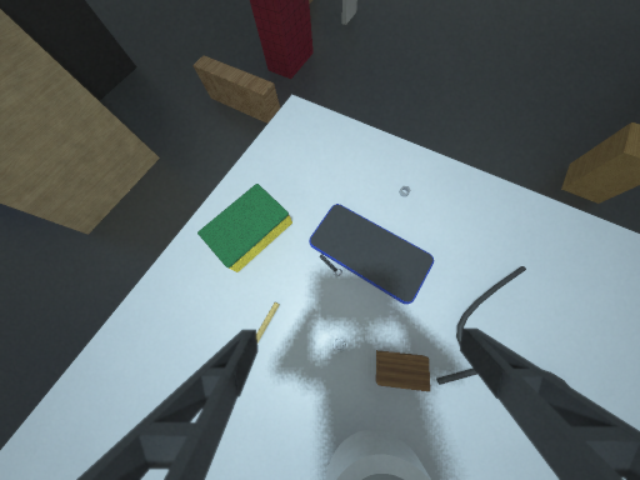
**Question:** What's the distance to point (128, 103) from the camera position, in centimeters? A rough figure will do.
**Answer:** Along the camera's viewing axis, point (128, 103) is 161cm out.

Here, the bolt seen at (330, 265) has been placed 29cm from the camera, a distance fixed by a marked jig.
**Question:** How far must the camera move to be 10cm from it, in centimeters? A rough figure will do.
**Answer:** That comes to 19cm.

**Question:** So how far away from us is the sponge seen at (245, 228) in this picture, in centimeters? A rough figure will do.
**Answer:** The z-distance from the camera to the sponge seen at (245, 228) is 29cm.

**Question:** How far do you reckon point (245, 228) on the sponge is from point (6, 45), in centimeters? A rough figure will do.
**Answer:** The vector from point (245, 228) on the sponge to point (6, 45) has a length of 126cm.

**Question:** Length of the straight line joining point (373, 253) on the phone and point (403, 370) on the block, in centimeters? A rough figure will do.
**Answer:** Measured in 3D, the distance from point (373, 253) on the phone to point (403, 370) on the block is 13cm.

